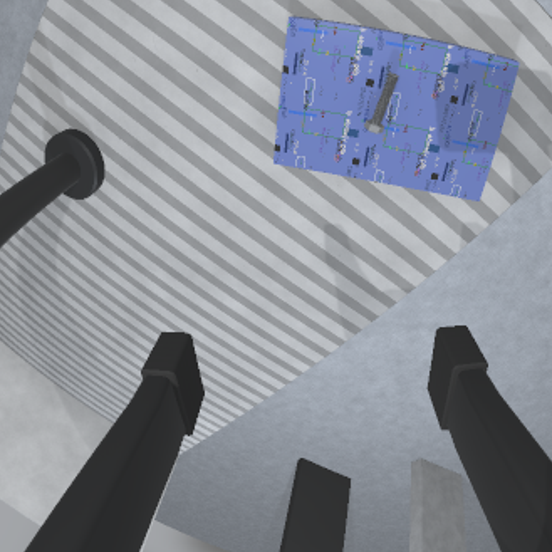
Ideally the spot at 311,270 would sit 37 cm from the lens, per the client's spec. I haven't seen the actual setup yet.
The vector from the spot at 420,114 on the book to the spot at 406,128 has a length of 2 cm.
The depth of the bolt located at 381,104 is 33 cm.
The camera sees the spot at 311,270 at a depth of 50 cm.
